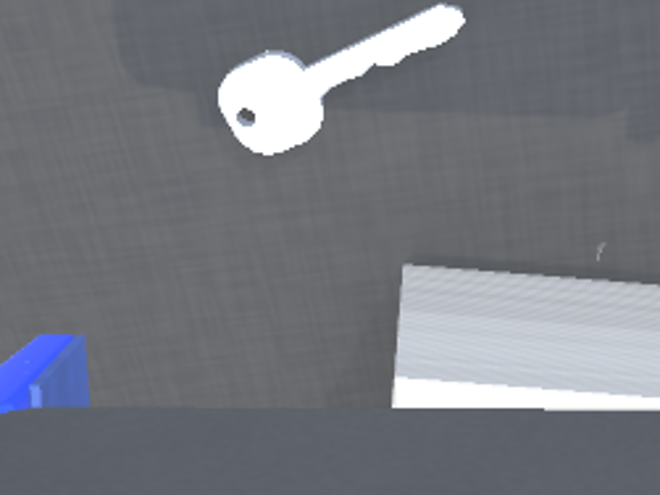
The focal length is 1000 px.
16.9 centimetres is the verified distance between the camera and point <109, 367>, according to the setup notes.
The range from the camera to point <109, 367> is 16.9 centimetres.
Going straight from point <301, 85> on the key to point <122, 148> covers 2.9 centimetres.
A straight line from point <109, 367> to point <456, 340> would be 6.3 centimetres long.
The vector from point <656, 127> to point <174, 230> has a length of 7.3 centimetres.
